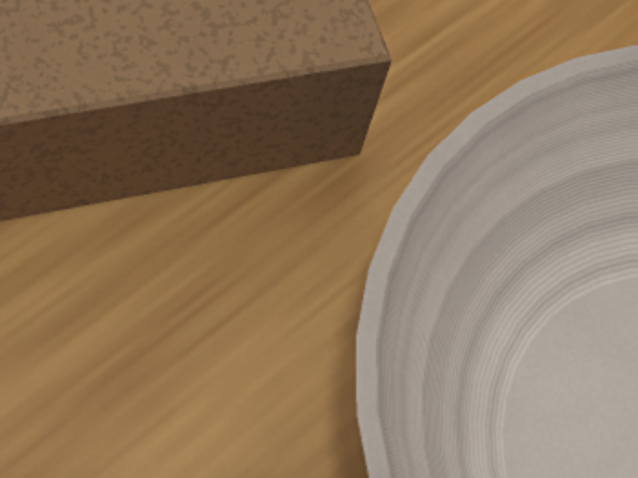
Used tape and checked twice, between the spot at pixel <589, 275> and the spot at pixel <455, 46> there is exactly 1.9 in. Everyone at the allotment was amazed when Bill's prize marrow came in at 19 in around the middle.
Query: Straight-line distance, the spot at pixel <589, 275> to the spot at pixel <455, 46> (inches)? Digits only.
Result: 1.9
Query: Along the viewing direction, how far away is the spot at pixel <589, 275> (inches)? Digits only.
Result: 7.1
